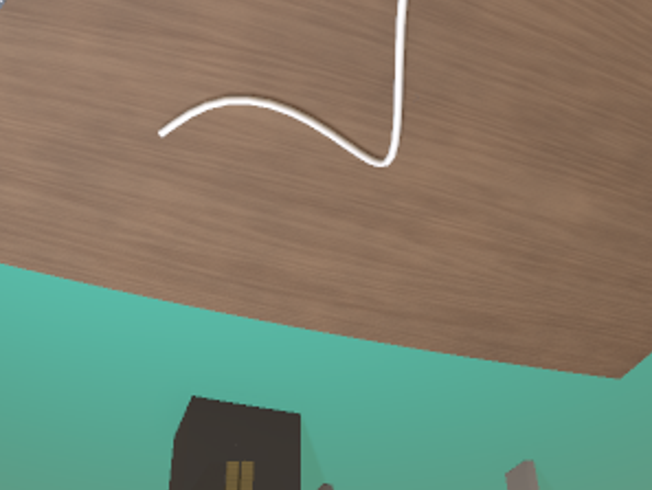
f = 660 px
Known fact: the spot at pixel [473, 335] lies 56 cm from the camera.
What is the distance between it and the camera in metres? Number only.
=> 0.56
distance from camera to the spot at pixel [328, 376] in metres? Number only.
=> 2.611
